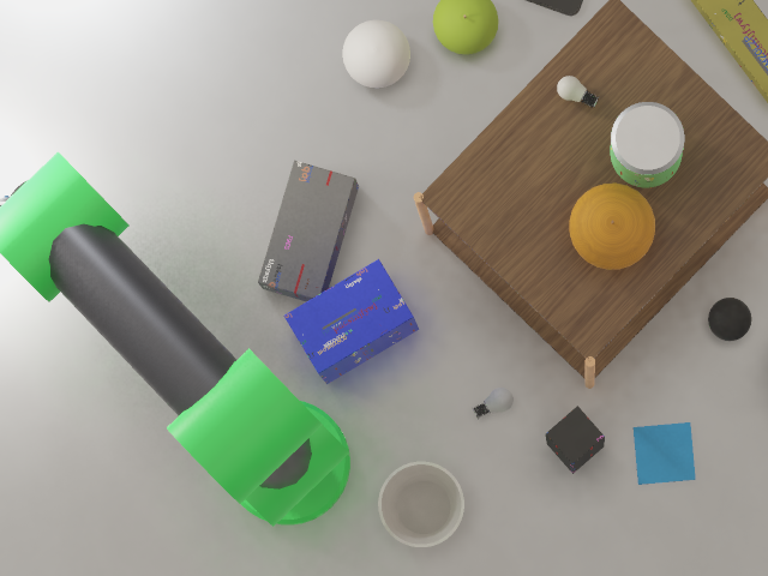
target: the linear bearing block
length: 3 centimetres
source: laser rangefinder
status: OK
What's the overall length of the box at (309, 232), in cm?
I'd say 13 centimetres.
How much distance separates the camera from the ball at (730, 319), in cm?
Depth: 482 centimetres.
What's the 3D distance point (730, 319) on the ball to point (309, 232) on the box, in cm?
About 42 centimetres.
